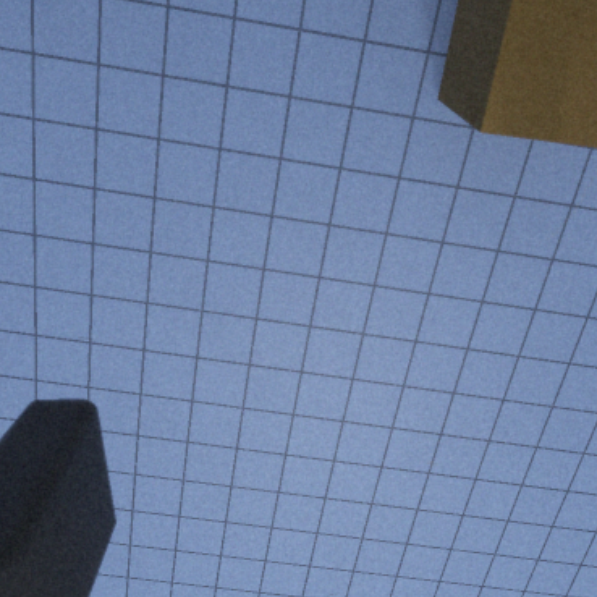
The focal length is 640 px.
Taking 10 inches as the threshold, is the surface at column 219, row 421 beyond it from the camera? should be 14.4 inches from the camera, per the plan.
no
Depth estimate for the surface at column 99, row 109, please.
6.3 inches
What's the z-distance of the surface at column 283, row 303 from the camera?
7.3 inches
